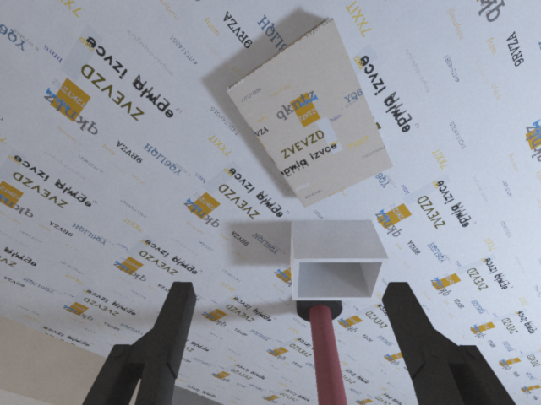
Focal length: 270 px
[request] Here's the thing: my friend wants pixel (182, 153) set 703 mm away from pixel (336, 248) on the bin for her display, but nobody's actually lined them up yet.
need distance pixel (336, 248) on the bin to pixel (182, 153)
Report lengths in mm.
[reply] 243
